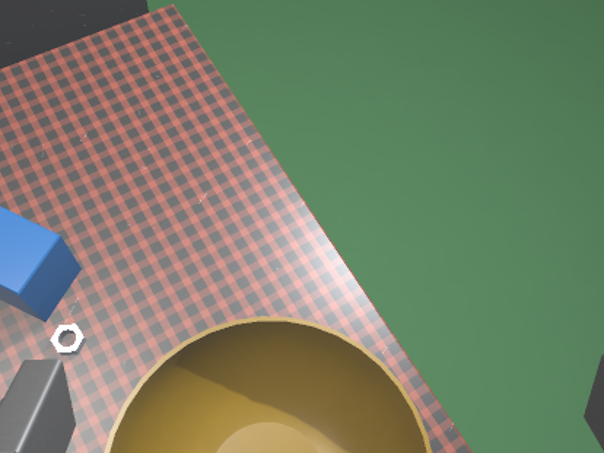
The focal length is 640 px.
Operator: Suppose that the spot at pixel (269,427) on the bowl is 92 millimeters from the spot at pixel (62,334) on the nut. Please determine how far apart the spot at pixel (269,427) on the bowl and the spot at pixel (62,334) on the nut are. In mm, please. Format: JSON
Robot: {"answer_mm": 92}
